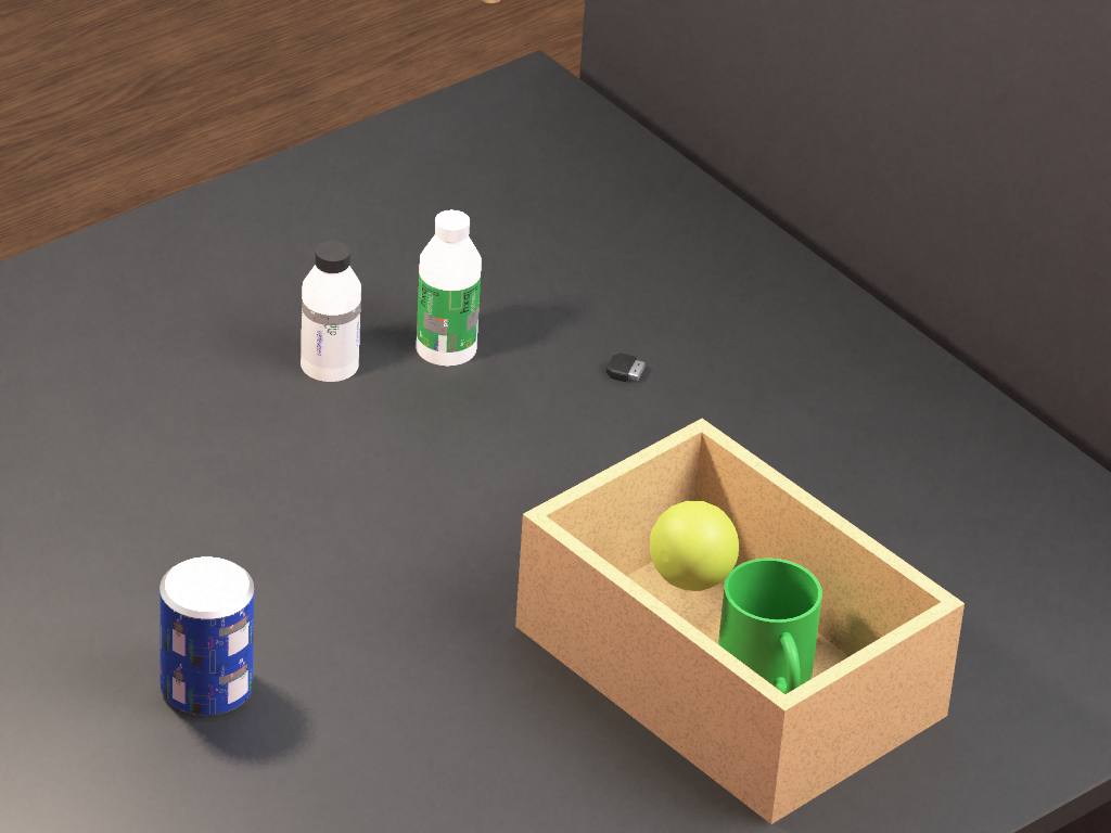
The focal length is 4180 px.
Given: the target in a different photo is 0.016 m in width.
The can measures 0.07 m across.
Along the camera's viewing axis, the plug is 3.7 m out.
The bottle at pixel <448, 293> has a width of 0.05 m.
